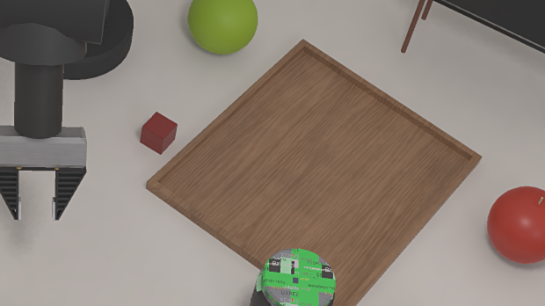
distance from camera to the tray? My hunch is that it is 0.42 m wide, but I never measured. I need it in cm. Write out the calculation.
Physical size ≈ 25.6 cm
Edges: (226, 110), (410, 241)
Size in the image = sqrt((410 - 226)^2 + (241 - 110)^2) = 226 px
Focal length ≈ 1290 px
Depth = focal length * physical size / size in the image = 1290 * 25.6 / 226 = 146.1 cm
